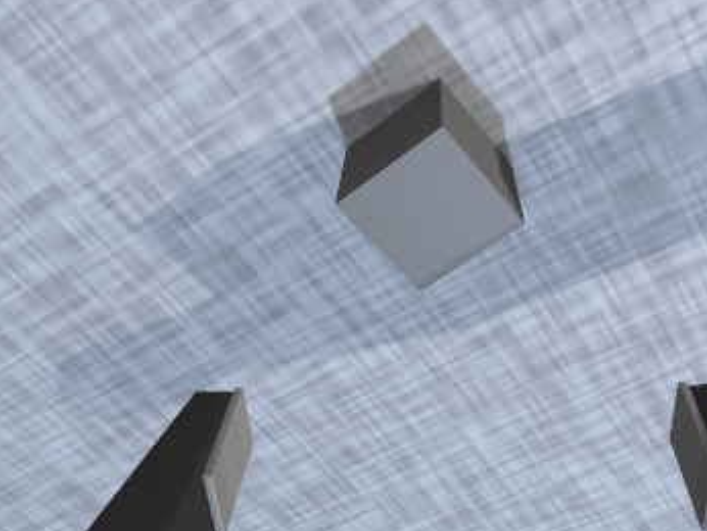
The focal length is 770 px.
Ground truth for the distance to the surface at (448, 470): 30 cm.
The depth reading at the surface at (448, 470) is 30 cm.
